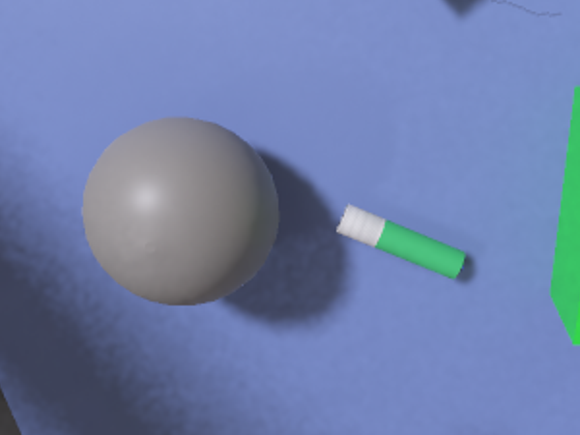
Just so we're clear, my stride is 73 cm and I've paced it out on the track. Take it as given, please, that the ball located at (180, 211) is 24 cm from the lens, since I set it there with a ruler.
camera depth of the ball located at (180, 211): 24 cm.
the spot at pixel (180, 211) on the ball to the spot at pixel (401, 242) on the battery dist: 11 cm.
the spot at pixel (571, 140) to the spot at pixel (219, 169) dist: 15 cm.
